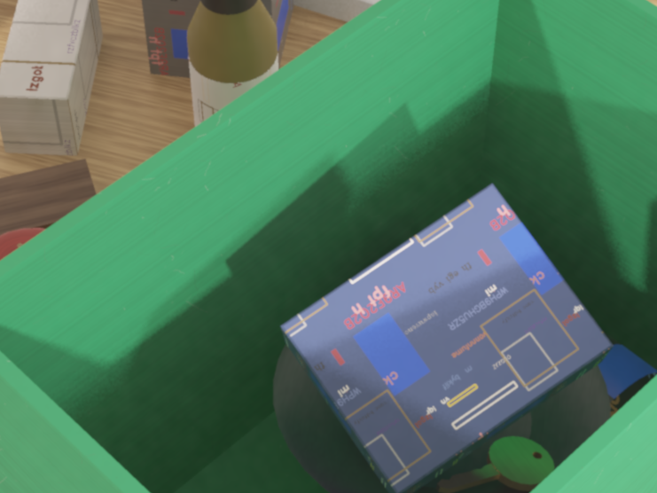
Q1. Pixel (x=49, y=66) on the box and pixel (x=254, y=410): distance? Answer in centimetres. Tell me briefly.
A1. As the crow flies, pixel (x=49, y=66) on the box to pixel (x=254, y=410) is 23.7 centimetres.

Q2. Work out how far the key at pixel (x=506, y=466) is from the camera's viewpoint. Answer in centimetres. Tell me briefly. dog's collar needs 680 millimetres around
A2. The camera sees the key at pixel (x=506, y=466) at a depth of 64.9 centimetres.

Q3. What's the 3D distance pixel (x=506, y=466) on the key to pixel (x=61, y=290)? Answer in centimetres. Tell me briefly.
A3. The distance from pixel (x=506, y=466) on the key to pixel (x=61, y=290) is 18.9 centimetres.

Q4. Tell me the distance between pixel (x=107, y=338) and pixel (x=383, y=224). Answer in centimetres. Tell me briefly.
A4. The 3D distance between pixel (x=107, y=338) and pixel (x=383, y=224) comes to 17.2 centimetres.

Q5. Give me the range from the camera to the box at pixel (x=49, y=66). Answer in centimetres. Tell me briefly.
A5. The camera is separated from the box at pixel (x=49, y=66) by 88.7 centimetres.

